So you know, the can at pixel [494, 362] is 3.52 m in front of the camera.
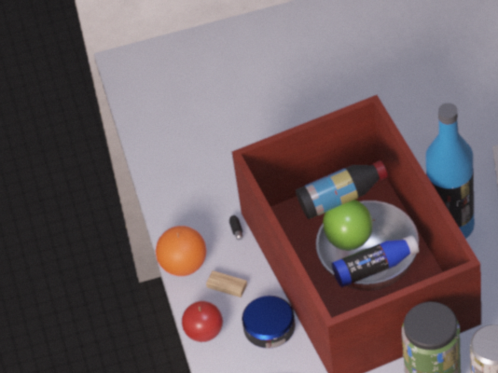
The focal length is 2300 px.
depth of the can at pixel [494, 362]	3.52 m
